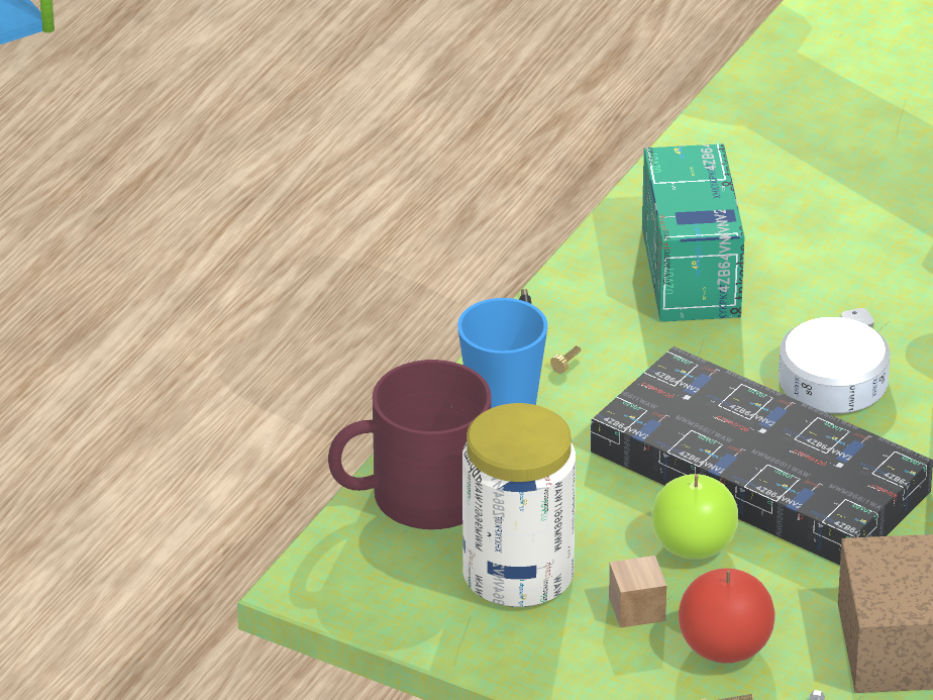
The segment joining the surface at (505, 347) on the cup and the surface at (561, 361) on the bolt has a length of 0.06 metres.
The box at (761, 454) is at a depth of 3.44 metres.
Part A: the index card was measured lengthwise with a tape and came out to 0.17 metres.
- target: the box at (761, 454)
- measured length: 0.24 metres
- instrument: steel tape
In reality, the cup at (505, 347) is 0.06 metres wide.
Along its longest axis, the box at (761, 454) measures 0.24 metres.
